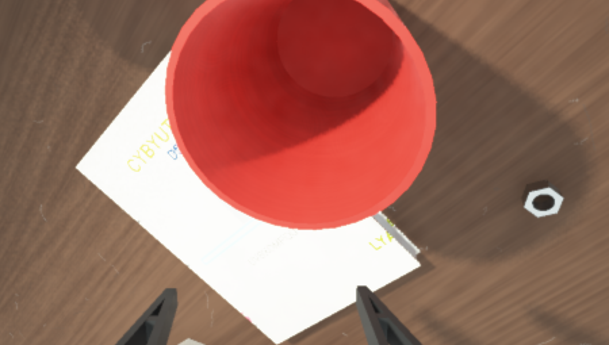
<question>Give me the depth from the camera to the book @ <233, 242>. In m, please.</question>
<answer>around 0.309 meters</answer>
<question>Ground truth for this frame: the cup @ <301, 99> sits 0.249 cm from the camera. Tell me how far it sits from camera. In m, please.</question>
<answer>0.249 cm can't be right. It looks like about 0.249 meters.</answer>
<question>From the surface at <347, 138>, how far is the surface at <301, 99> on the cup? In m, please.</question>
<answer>around 0.042 meters</answer>
